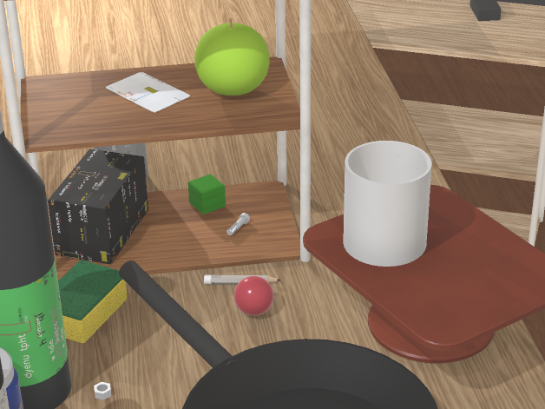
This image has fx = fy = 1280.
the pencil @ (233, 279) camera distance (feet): 4.7
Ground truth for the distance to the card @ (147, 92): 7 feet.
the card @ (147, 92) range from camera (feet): 7
